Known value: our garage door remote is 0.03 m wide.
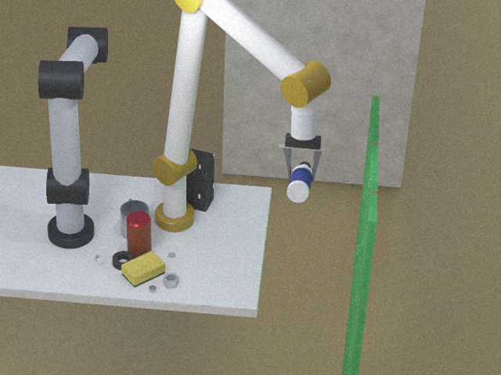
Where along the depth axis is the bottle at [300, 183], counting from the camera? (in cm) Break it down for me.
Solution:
Actual span ~ 5.0 cm
Endpoints: (290, 179), (310, 184)
Span in pixels = sqrt((310 - 290)**2 + (184 - 179)**2) = 21 px
Focal length ~ 1350 px
Depth = focal length * actual span / span in pixels = 1350 * 5.0 / 21 = 321.4 cm
